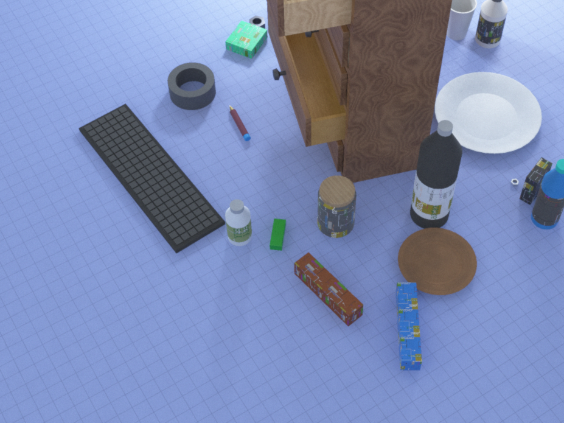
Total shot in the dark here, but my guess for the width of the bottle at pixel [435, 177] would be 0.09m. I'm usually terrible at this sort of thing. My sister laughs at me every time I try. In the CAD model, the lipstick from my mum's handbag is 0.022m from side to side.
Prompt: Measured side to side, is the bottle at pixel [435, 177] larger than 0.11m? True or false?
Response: false

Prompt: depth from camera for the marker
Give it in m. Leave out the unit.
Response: 2.31

